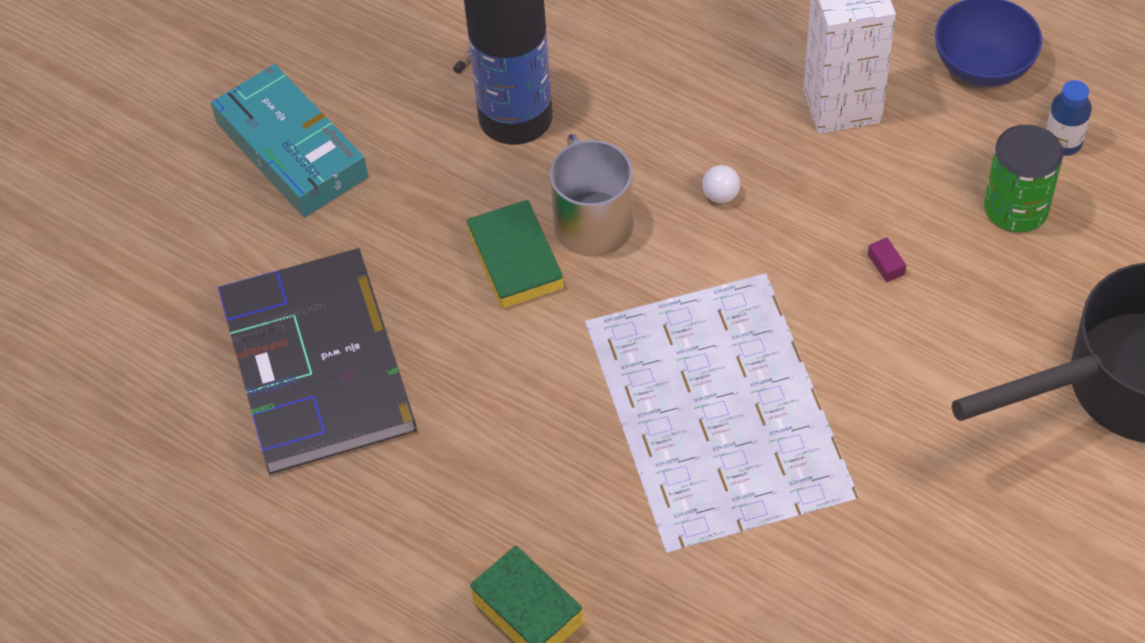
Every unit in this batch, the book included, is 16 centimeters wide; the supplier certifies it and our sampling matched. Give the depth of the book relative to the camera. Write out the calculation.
True size: about 16.0 cm, as given
Endpoints: (243, 380), (387, 338)
Size in pixels = sqrt((387 - 243)^2 + (380 - 338)^2) = 150 px
Focal length: about 2100 px
Distance = focal length * true size / size in pixels = 2100 * 16.0 / 150 = 224.0 cm
